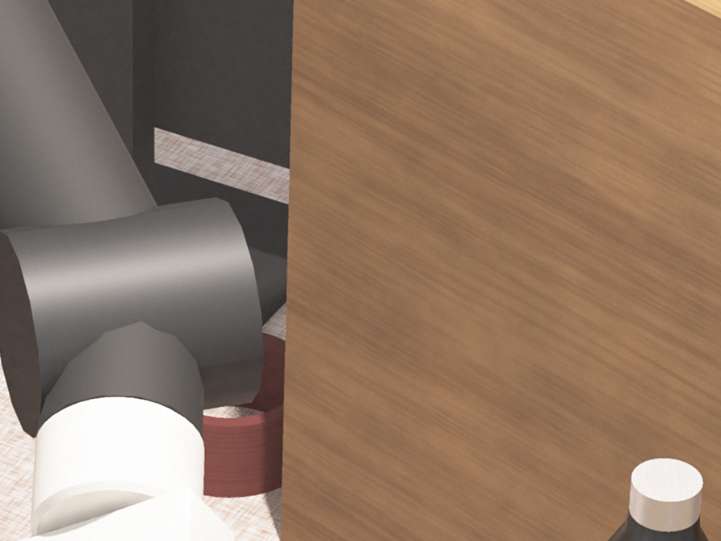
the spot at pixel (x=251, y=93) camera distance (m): 2.33
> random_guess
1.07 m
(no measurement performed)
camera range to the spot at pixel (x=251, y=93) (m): 2.33
